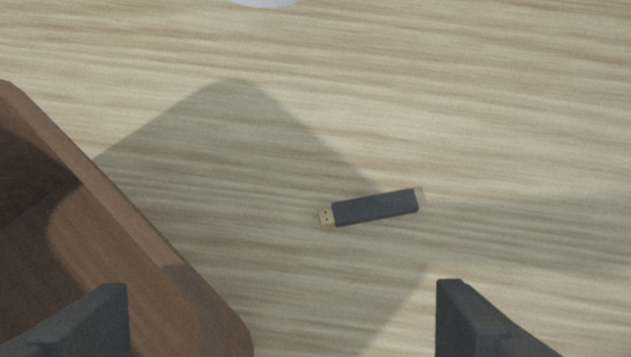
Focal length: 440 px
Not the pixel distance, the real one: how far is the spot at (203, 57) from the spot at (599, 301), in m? 0.234 metres
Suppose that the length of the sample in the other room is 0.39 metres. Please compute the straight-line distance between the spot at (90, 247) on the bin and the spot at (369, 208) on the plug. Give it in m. 0.129 metres
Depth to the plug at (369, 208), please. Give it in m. 0.206 metres
